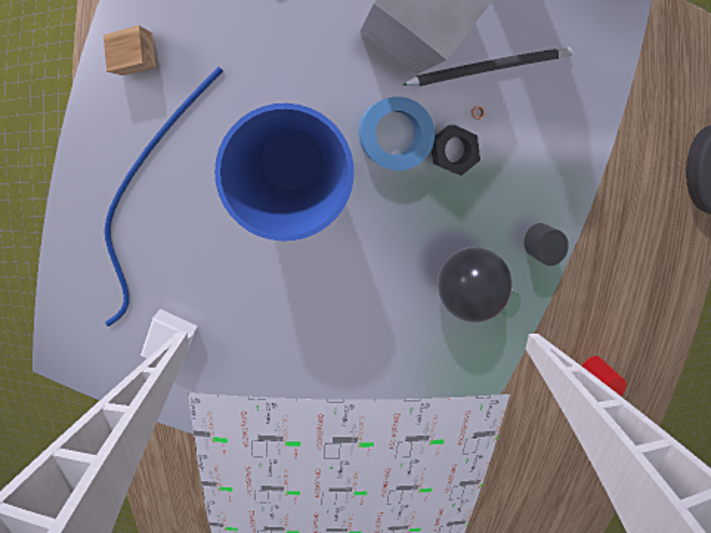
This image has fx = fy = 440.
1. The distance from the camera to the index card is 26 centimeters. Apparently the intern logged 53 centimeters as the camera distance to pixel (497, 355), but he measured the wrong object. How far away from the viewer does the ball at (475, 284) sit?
30 centimeters
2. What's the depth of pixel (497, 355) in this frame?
38 centimeters
